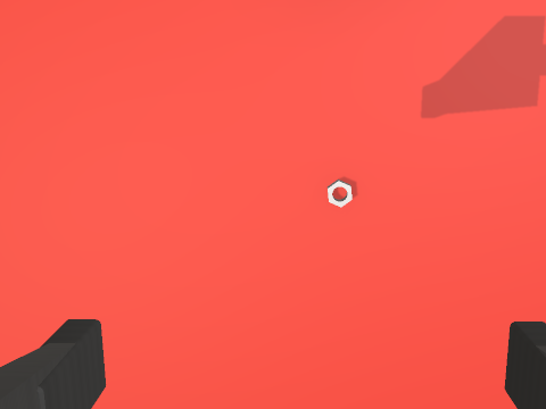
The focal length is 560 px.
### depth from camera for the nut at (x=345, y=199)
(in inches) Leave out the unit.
11.9

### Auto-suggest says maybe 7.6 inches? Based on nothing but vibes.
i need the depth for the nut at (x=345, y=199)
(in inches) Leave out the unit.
11.9

